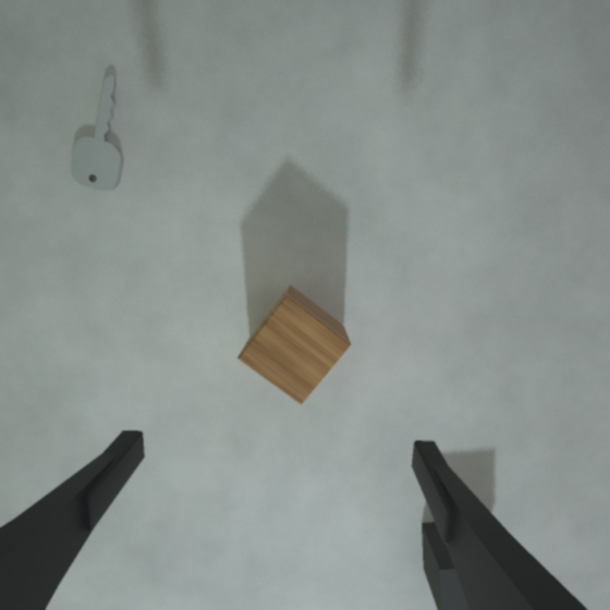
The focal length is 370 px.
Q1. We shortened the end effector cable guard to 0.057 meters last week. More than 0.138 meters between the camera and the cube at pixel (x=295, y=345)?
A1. yes

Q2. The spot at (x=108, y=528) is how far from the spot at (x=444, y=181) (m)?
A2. The direct distance between the spot at (x=444, y=181) and the spot at (x=108, y=528) works out to 0.281 meters.

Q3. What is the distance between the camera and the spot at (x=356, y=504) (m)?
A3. The depth of the spot at (x=356, y=504) is 0.225 meters.

